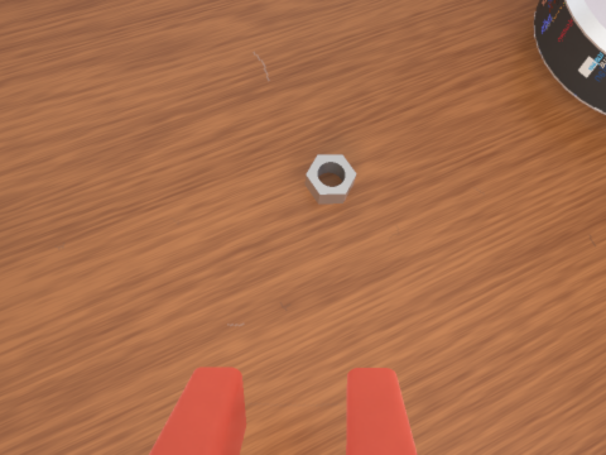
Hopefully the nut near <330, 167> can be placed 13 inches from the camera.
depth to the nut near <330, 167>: 8.5 inches
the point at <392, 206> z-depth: 8.5 inches
